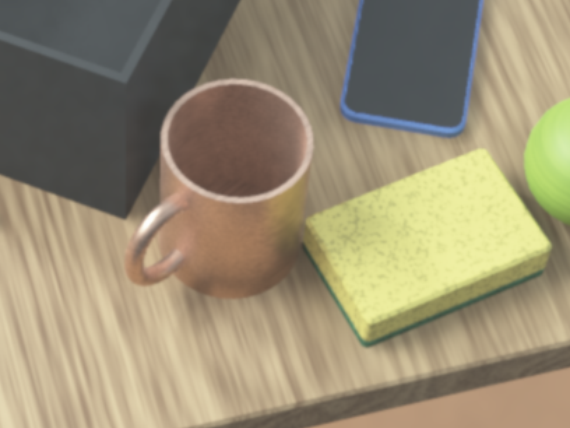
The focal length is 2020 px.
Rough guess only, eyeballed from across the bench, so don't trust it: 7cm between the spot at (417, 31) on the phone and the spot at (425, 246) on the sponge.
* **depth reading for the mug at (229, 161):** 107.8cm
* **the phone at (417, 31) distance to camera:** 115.4cm
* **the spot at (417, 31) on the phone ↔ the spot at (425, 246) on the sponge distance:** 16cm
